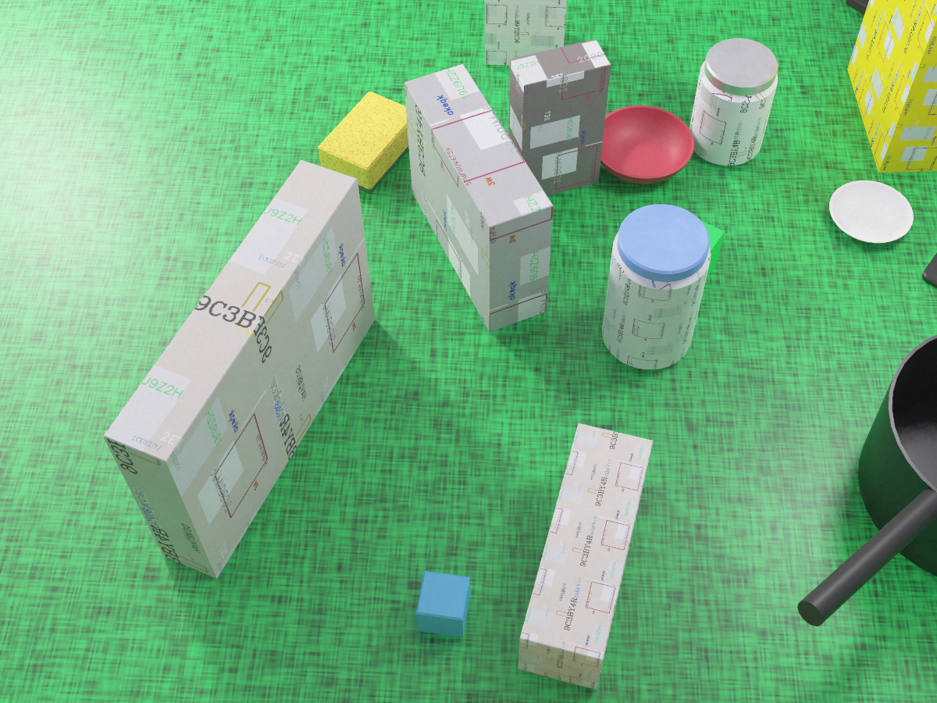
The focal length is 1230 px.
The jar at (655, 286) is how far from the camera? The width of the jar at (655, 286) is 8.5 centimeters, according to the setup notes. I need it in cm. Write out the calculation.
Real size ≈ 8.5 cm (from the question)
Edge pixels: (608, 280), (702, 293)
Size in pixels = √((702 - 608)² + (293 - 280)²) = 95 px
Distance from the camera = focal length · real size / size in pixels = 1230 · 8.5 / 95 = 110.1 cm
